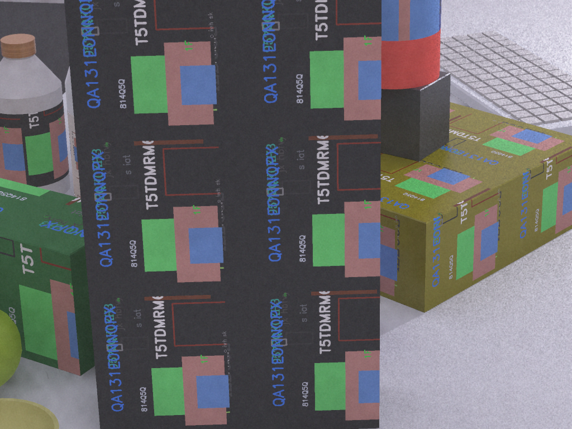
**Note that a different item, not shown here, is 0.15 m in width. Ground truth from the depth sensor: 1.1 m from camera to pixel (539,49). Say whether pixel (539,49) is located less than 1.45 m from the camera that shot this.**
yep

